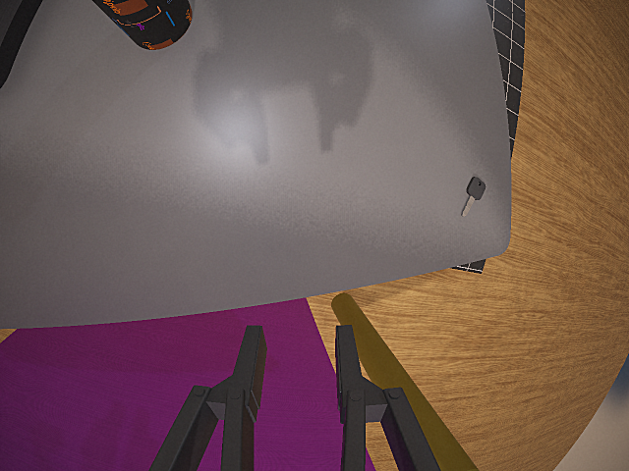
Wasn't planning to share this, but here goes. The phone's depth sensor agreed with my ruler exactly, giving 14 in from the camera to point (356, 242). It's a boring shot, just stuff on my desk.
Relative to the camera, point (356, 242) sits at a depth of 14 in.
